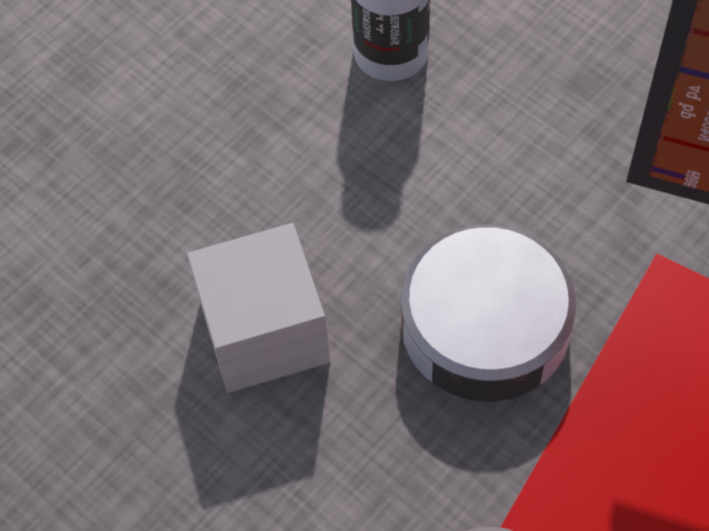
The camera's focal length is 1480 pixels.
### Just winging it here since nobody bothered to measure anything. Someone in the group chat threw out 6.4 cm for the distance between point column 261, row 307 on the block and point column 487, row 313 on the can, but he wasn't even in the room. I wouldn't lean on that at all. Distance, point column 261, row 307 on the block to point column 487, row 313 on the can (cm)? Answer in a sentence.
Measured point to point, point column 261, row 307 on the block and point column 487, row 313 on the can are 10.9 cm apart.

